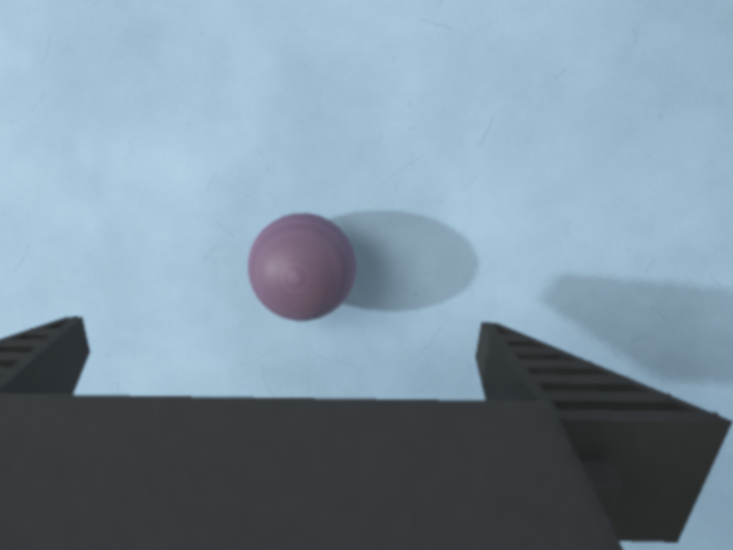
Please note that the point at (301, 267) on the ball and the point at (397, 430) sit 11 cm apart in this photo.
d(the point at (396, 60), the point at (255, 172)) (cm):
7
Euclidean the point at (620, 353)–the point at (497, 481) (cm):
17
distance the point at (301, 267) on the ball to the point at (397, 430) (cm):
11
